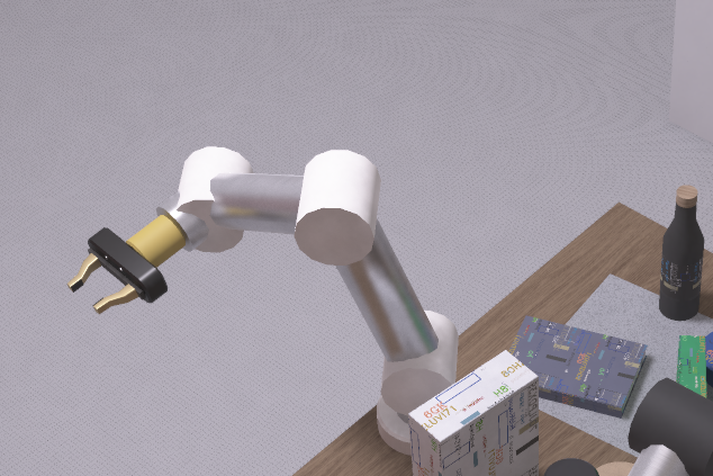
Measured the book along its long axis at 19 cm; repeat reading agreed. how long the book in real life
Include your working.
Actual size ≈ 19.0 cm (from the question)
So the length is 19.0 cm.
